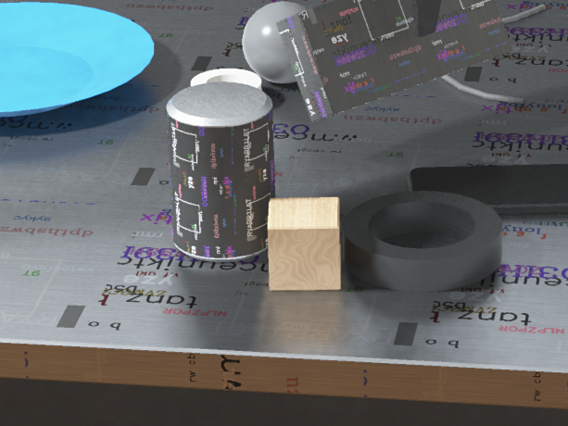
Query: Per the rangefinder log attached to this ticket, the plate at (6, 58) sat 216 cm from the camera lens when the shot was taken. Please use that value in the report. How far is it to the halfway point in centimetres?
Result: 108
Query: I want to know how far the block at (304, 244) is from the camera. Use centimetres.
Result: 175
